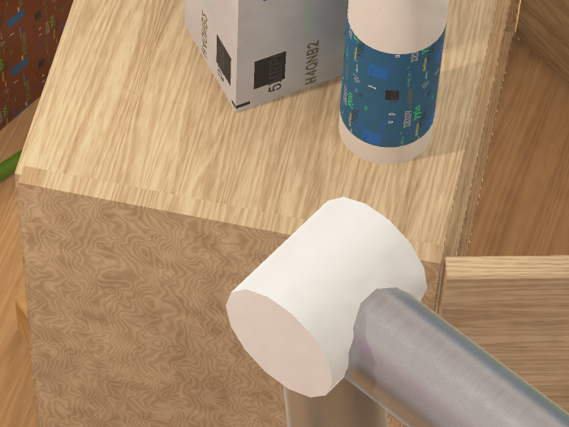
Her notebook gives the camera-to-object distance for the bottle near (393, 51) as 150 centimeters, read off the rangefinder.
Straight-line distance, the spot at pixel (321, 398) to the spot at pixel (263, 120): 27.7 centimeters.
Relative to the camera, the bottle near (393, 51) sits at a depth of 150 centimeters.
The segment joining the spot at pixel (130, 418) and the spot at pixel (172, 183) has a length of 25.3 centimeters.
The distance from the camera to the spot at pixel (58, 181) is 157.2 centimeters.
